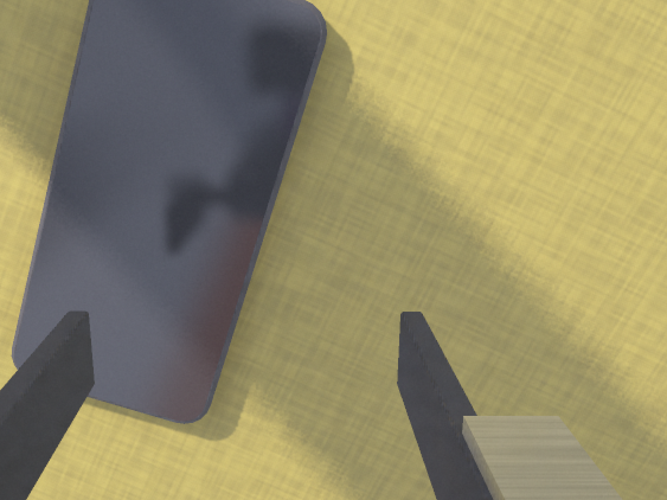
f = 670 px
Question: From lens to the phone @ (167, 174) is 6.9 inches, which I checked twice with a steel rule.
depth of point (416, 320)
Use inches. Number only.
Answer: 5.2

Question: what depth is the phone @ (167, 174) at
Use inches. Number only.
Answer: 6.9

